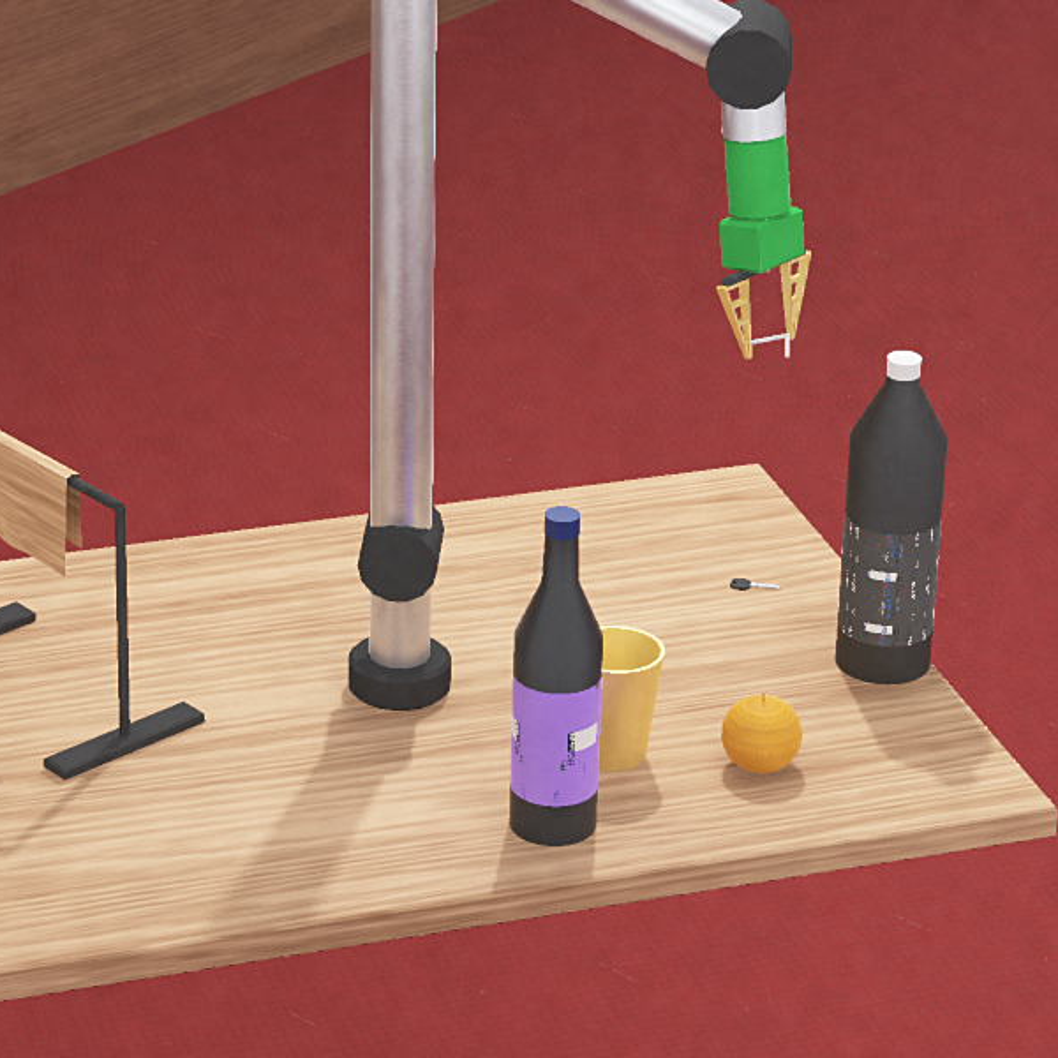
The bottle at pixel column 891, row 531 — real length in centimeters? 32
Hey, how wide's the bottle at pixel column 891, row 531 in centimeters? 9
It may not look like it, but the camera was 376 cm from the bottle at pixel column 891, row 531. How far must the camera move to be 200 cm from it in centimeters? 176
